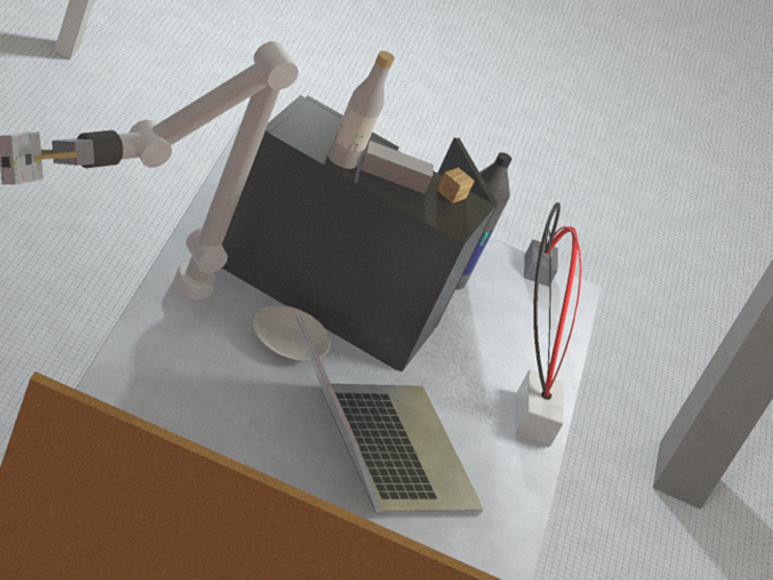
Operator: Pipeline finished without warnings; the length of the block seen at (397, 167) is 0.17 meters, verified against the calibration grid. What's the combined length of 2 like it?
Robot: That would be 0.34 meters.
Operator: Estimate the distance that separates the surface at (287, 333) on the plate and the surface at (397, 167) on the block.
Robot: Straight line: 0.49 meters.
